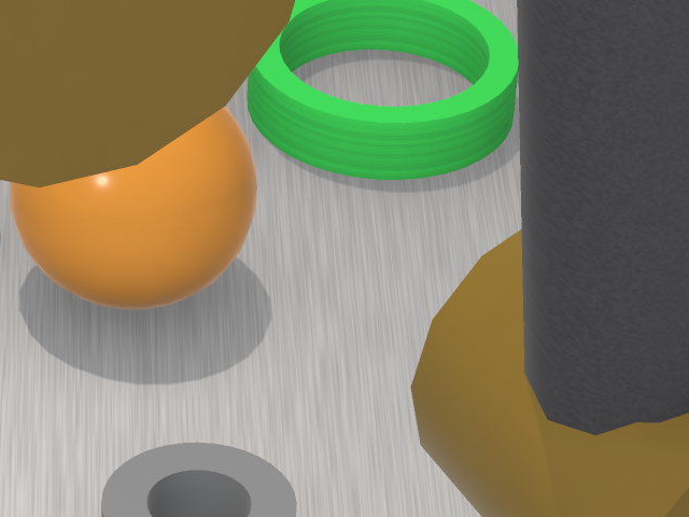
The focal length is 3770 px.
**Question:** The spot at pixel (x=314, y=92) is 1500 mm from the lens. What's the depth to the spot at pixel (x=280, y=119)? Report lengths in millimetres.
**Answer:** About 1506 mm

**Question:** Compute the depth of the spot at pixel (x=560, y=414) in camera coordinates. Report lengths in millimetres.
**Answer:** About 1069 mm

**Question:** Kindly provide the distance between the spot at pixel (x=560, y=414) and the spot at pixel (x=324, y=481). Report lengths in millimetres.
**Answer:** About 282 mm

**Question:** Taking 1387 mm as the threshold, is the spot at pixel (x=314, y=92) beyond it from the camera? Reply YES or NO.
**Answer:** YES

